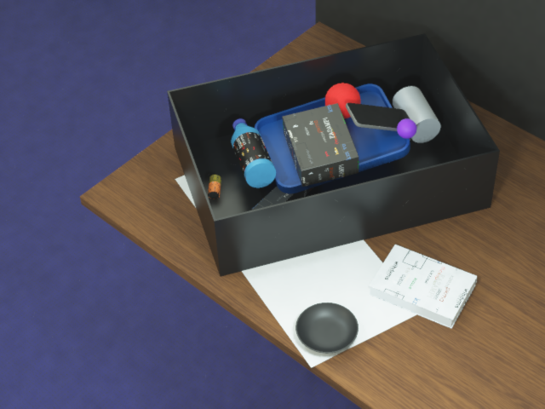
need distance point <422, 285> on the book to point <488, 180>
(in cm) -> They're about 28 cm apart.
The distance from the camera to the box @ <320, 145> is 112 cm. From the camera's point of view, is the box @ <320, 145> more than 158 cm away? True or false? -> false
